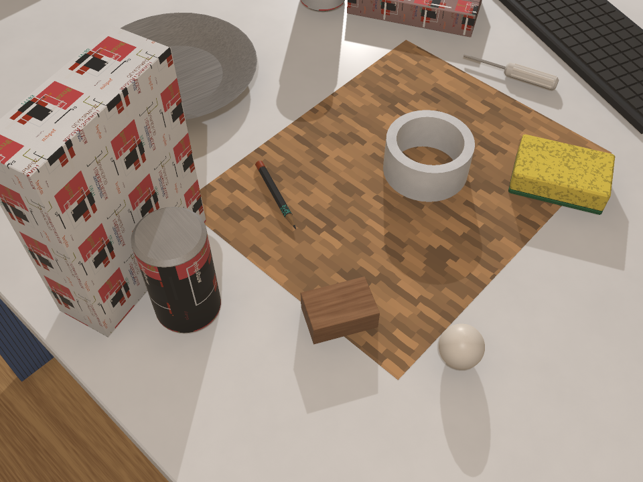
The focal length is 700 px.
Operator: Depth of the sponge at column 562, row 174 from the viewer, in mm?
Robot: 774 millimeters
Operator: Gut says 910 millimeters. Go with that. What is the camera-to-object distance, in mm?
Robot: 774 millimeters
